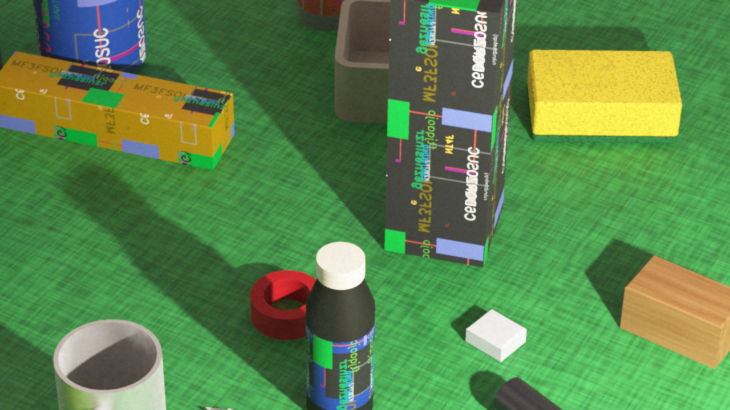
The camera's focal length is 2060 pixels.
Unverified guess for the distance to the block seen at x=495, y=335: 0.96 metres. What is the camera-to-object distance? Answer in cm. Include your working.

Physical span ~ 3.3 cm
Endpoints: (474, 322), (517, 348)
Span in the image = sqrt((517 - 474)**2 + (348 - 322)**2) = 50 px
Distance = focal length * physical span / span in the image = 2060 * 3.3 / 50 = 136.0 cm
